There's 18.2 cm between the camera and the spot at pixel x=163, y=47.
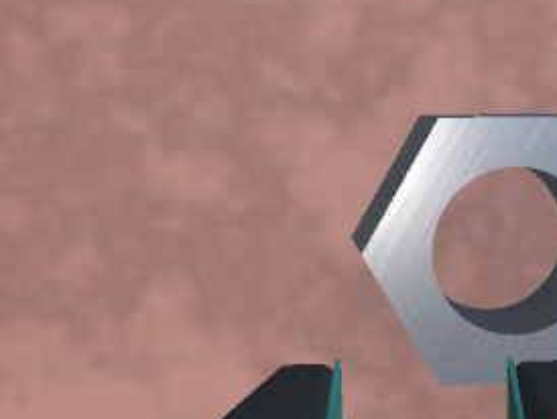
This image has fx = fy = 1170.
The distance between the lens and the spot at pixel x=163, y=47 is 18.2 cm.
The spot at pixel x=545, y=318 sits 17.1 cm from the camera.
